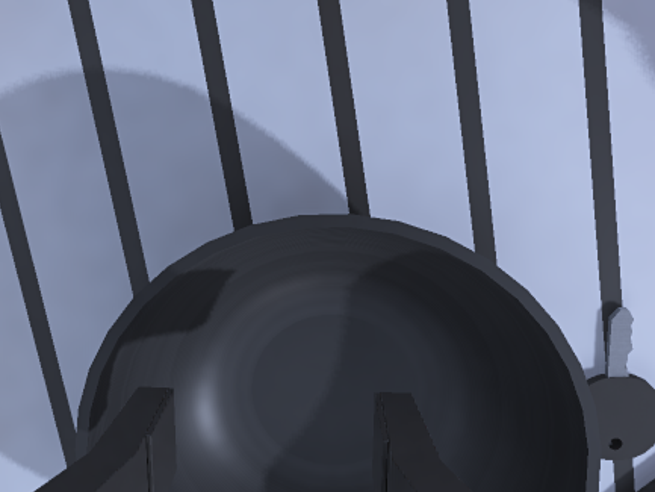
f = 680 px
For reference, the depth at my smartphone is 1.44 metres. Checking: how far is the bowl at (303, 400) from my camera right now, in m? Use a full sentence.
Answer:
The bowl at (303, 400) sits 0.208 metres from the camera.
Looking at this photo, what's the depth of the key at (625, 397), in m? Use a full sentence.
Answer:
The distance between the lens and the key at (625, 397) is 0.208 metres.
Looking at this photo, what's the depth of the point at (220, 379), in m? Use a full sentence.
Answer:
The scene depth at the point at (220, 379) is 0.206 metres.
